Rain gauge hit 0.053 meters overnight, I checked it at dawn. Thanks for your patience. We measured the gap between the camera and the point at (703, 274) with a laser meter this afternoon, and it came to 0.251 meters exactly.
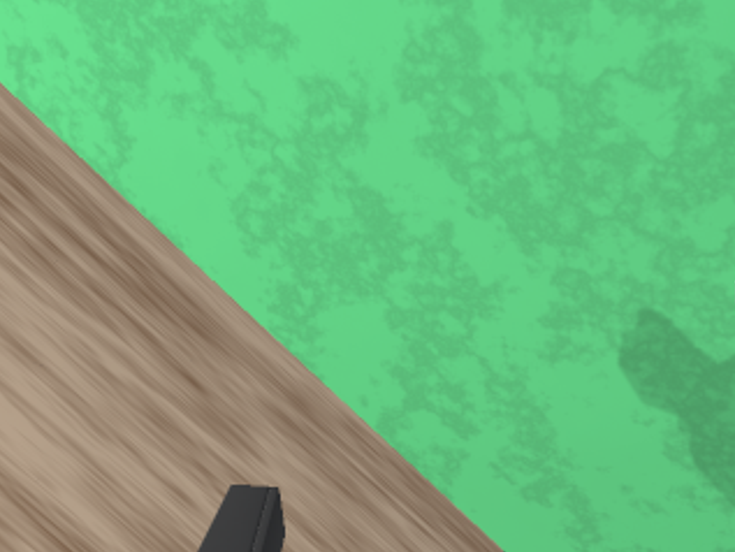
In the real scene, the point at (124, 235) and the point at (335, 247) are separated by 0.303 meters, point to point.
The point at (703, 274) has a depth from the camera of 0.251 meters.
